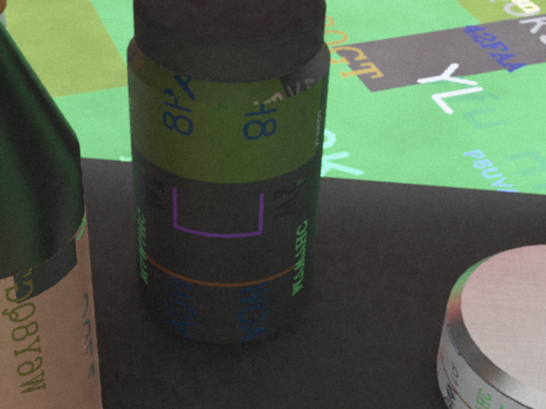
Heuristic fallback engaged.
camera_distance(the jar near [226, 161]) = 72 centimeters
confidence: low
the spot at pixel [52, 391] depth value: 28.1 centimeters.
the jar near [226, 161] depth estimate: 32.9 centimeters.
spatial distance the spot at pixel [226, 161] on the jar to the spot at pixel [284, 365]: 8.7 centimeters.
